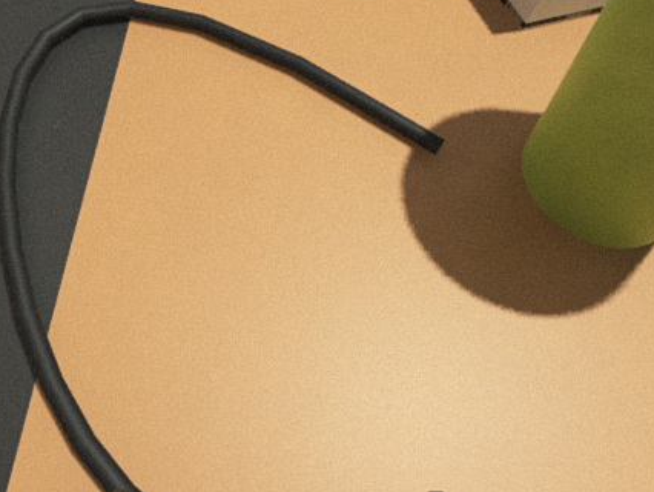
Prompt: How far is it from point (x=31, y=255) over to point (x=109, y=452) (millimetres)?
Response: Measured in 3D, the distance from point (x=31, y=255) to point (x=109, y=452) is 67 mm.

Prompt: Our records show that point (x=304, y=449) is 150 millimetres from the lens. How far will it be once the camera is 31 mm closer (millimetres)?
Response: That comes to 119 mm.

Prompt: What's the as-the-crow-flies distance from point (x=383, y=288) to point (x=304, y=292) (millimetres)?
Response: The vector from point (x=383, y=288) to point (x=304, y=292) has a length of 26 mm.

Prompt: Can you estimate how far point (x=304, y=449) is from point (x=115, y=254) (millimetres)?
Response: A string stretched from point (x=115, y=254) to point (x=304, y=449) would measure 85 mm.

